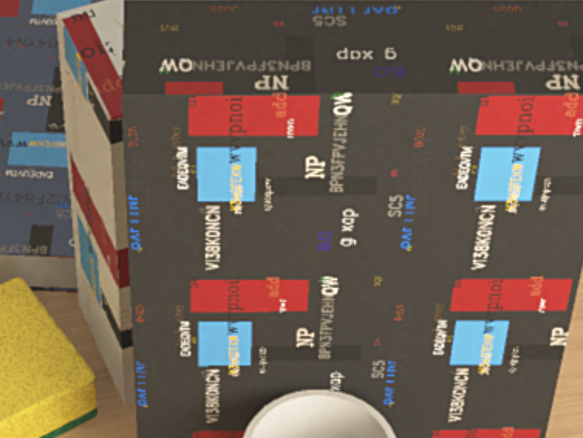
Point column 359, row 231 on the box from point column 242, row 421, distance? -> 13.6 centimeters
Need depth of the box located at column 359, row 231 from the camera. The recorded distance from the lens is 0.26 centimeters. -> I think there's been a mix-up: it looks like 82.4 centimeters, not 0.26 centimeters.
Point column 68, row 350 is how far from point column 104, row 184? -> 12 centimeters
